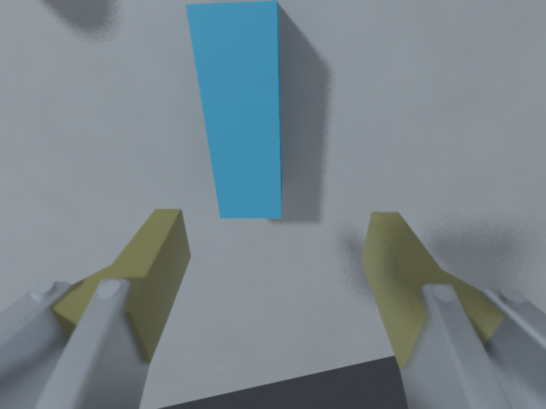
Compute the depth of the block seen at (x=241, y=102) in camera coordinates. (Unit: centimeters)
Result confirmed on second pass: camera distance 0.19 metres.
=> 19 centimetres.
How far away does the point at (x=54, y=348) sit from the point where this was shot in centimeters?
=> ~7.9 centimetres.
